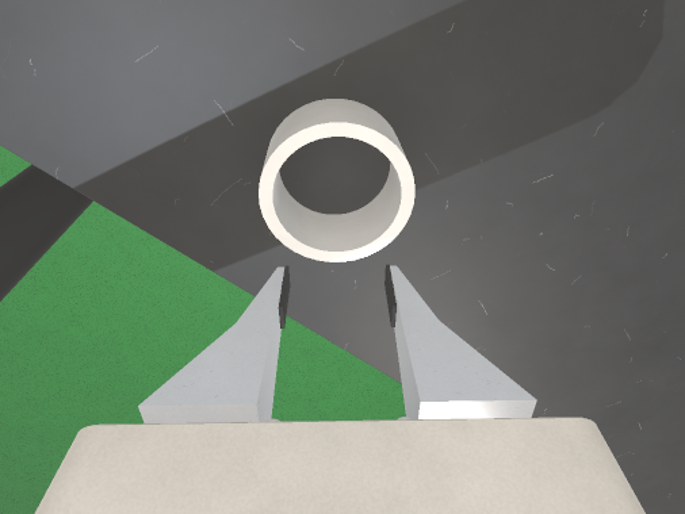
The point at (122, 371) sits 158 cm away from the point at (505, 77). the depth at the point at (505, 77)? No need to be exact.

27 cm

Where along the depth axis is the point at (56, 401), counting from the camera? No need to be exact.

159 cm

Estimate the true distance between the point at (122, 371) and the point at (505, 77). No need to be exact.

158 cm

